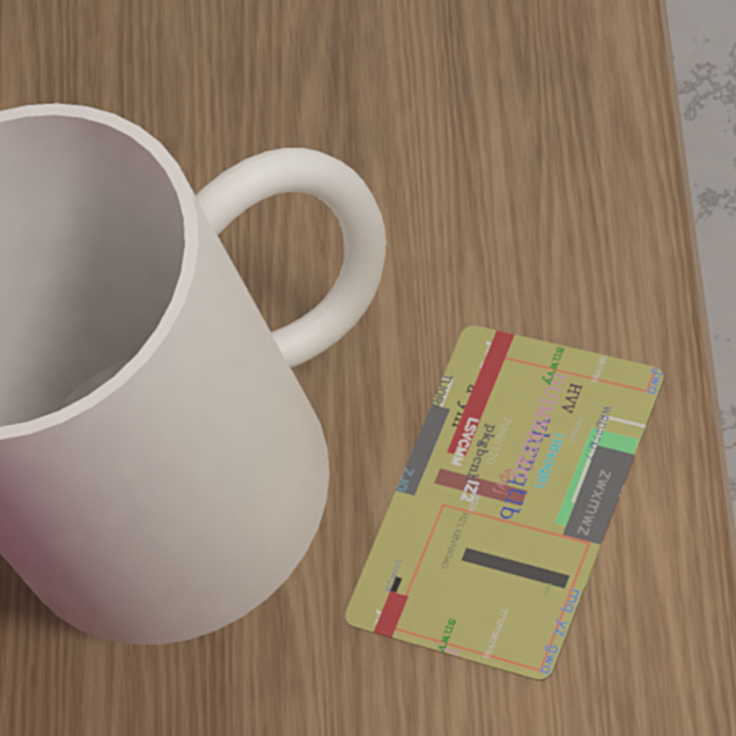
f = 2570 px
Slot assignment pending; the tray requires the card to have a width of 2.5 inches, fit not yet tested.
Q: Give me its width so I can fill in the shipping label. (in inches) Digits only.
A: 2.1
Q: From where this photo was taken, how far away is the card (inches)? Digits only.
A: 24.7
